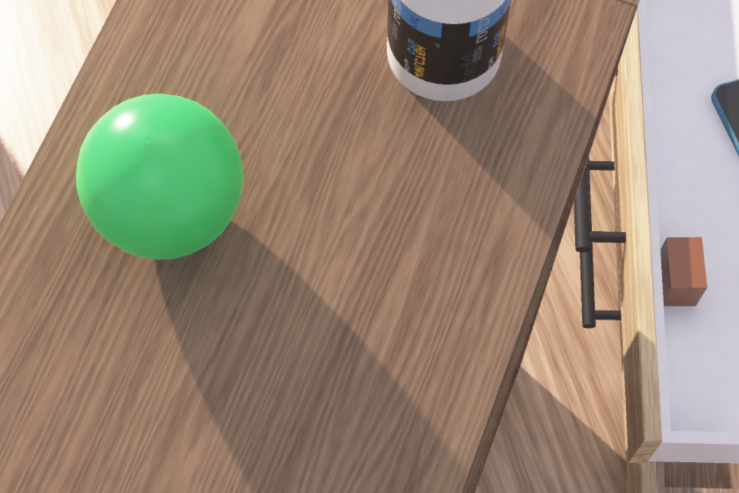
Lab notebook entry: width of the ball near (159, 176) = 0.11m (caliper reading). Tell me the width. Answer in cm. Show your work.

Physical size = 11.0 cm (given)
No estimate is needed, so the answer is 11.0 cm.
